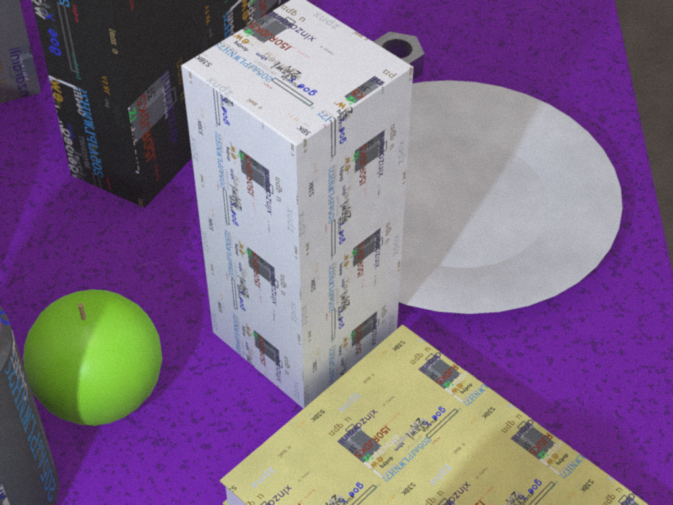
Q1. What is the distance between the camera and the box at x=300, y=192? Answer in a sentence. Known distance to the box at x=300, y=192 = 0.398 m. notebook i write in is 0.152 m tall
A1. The range from the camera to the box at x=300, y=192 is 0.398 m.

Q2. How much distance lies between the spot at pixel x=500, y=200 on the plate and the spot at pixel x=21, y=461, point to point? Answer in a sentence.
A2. Measured point to point, the spot at pixel x=500, y=200 on the plate and the spot at pixel x=21, y=461 are 0.253 m apart.

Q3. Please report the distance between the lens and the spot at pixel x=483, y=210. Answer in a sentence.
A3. The distance between the lens and the spot at pixel x=483, y=210 is 0.559 m.

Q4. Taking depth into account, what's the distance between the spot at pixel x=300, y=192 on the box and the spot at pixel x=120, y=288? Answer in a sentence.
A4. A string stretched from the spot at pixel x=300, y=192 on the box to the spot at pixel x=120, y=288 would measure 0.161 m.

